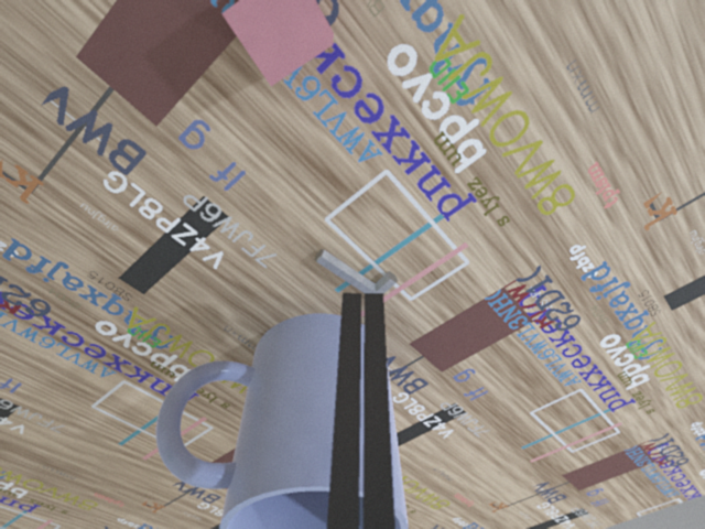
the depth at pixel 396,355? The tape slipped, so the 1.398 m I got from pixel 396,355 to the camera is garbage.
The camera is 0.253 m from pixel 396,355.
